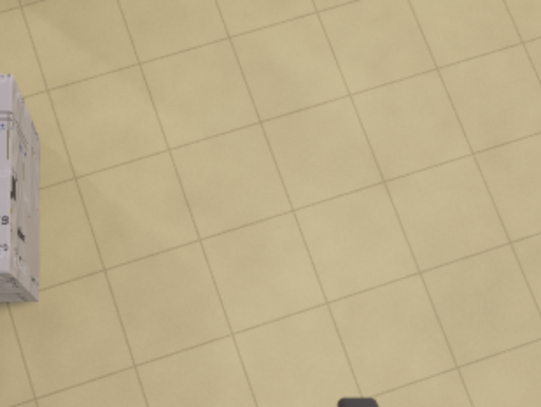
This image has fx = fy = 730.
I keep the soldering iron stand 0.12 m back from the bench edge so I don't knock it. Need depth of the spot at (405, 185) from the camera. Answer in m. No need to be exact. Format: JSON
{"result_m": 0.29}
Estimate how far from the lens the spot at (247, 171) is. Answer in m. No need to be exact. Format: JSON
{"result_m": 0.28}
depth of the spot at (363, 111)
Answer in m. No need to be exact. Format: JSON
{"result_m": 0.3}
